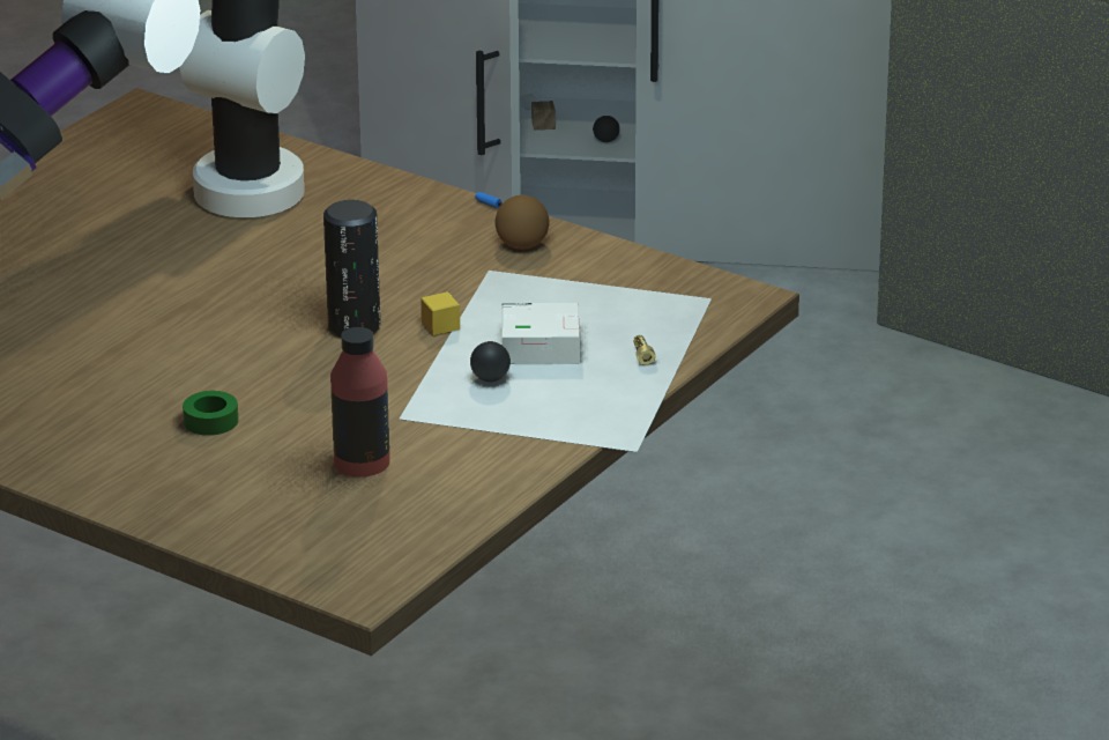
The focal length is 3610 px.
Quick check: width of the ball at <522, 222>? 0.05 m
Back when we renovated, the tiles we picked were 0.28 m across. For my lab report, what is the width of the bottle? 0.05 m
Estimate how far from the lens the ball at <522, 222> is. 3.75 m
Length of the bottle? 0.14 m
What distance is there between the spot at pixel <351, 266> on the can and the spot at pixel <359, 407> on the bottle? 0.26 m
